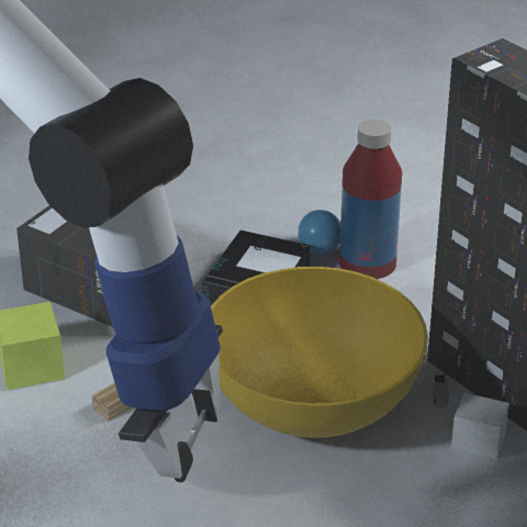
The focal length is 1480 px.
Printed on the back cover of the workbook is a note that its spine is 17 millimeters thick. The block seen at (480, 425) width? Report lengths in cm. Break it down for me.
Depth: about 118.1 cm
Edges: (455, 420), (504, 431)
Size in pixels = sqrt((504 - 455)^2 + (431 - 420)^2) = 50 px
Actual size = depth * size in pixels / focal length = 118.1 * 50 / 1480 = 4.0 cm
